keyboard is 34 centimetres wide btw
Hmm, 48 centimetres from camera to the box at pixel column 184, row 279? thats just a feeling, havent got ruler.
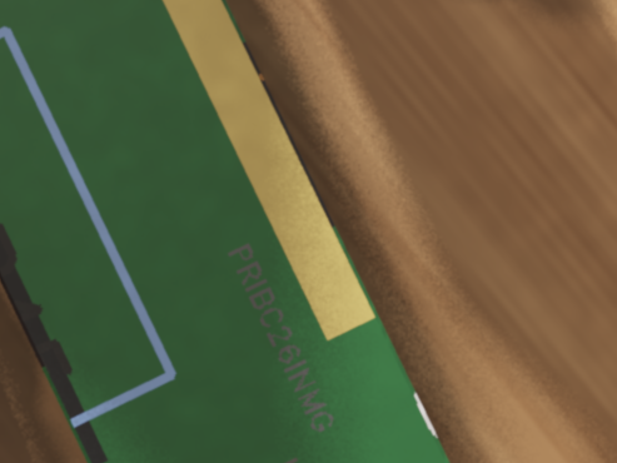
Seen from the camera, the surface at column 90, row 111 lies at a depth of 58 centimetres.
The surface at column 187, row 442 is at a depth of 58 centimetres.
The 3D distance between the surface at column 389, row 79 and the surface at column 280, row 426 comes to 11 centimetres.
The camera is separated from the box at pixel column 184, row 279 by 58 centimetres.
